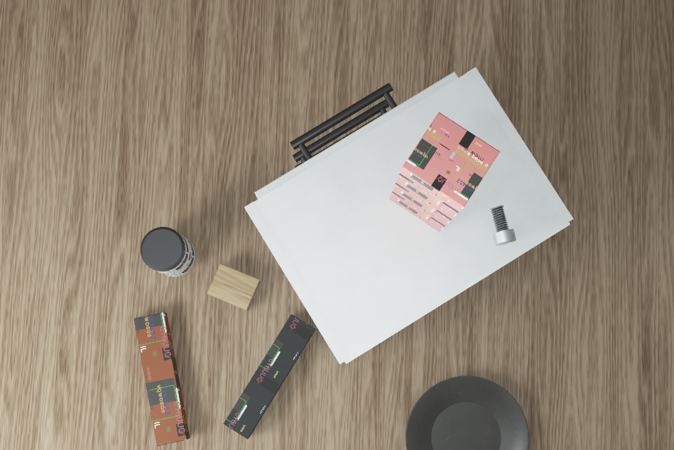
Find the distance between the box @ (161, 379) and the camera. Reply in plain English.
Roughly 61.2 inches.
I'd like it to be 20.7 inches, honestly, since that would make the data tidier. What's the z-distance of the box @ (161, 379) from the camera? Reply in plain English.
About 61.2 inches from the camera.
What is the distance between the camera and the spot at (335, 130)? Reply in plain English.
Approximately 52.1 inches.
